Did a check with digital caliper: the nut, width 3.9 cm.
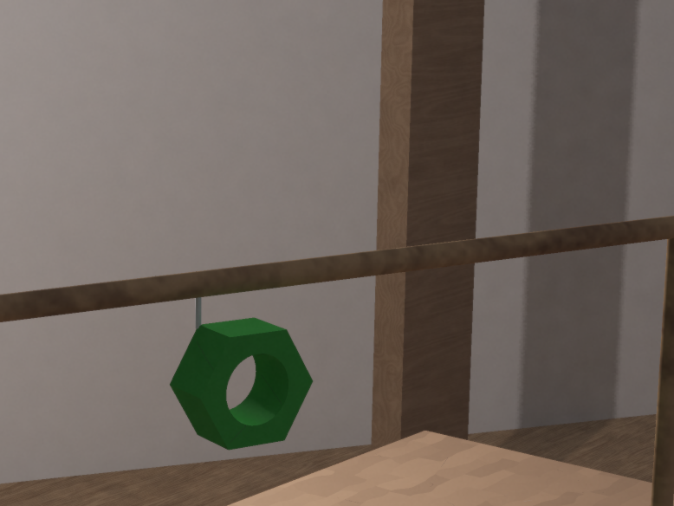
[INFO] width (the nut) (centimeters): 3.9
